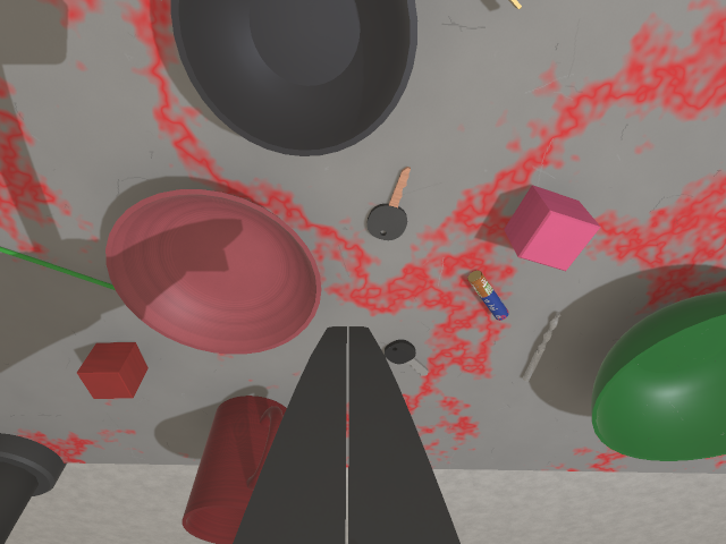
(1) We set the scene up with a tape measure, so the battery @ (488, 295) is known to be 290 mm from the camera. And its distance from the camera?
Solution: The distance between the lens and the battery @ (488, 295) is 290 mm.
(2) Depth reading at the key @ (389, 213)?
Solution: In camera coordinates, the key @ (389, 213) has a depth of 259 mm.
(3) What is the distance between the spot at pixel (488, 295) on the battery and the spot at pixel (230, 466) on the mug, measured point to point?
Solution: The straight-line distance between the spot at pixel (488, 295) on the battery and the spot at pixel (230, 466) on the mug is 230 mm.
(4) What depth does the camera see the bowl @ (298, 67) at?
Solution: The range from the camera to the bowl @ (298, 67) is 209 mm.
